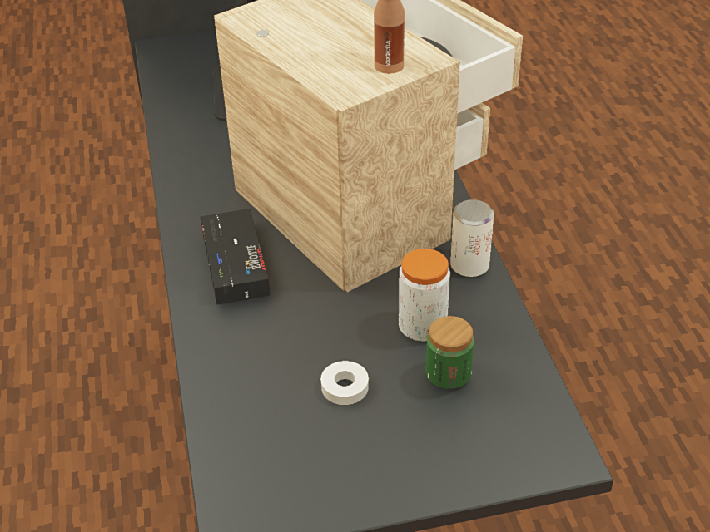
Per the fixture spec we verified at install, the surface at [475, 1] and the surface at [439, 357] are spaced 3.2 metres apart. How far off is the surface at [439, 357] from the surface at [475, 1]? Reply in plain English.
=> From what you told me, 3.2 metres.
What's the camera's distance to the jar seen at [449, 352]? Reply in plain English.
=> The depth is 1.54 metres.
